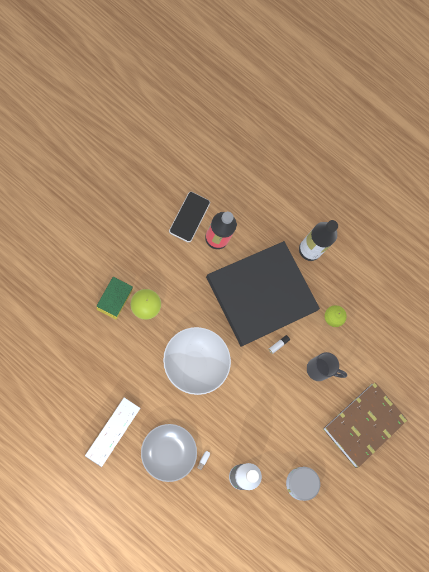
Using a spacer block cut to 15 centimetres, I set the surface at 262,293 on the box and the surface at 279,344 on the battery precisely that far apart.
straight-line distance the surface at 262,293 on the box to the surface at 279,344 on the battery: 15 centimetres
